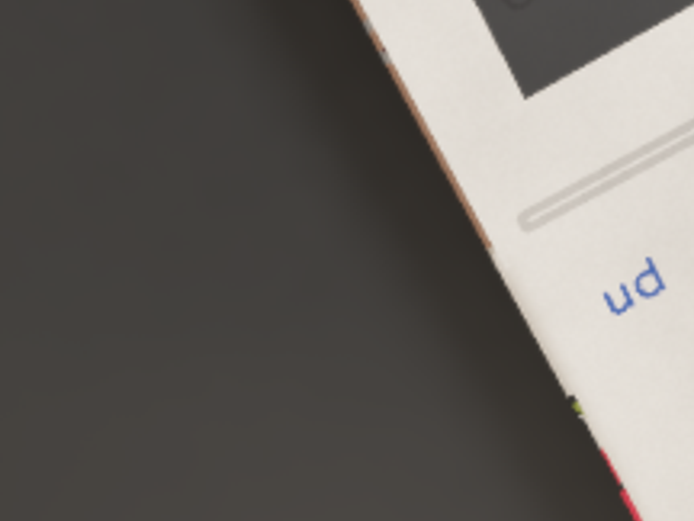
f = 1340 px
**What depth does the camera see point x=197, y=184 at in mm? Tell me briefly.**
Approximately 214mm.

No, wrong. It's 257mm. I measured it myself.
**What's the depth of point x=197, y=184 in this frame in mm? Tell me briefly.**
From what you told me, 257mm.

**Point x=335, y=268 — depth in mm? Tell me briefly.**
It's 264mm away.

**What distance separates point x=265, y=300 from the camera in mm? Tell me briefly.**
265mm.

